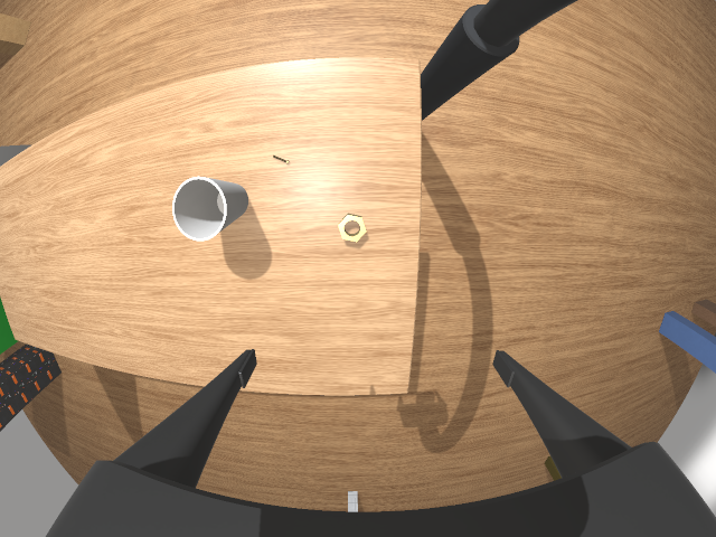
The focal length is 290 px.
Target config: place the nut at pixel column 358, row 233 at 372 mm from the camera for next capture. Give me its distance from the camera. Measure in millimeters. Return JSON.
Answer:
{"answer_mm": 371}
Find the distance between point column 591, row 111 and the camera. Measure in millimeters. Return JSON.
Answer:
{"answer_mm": 984}
